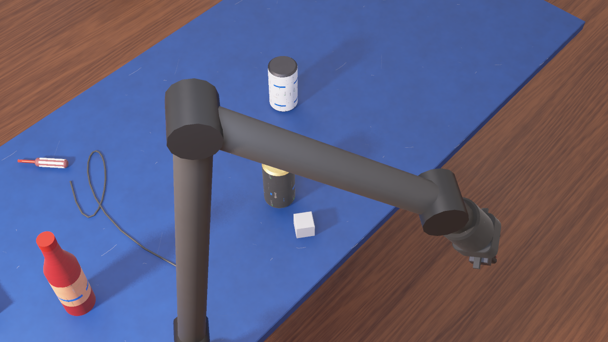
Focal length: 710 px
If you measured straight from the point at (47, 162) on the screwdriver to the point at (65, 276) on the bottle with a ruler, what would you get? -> 15.5 in
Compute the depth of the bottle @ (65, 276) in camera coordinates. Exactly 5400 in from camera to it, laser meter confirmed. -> That 5400 in doesn't fit this picture. I'd estimate 48.9 in.
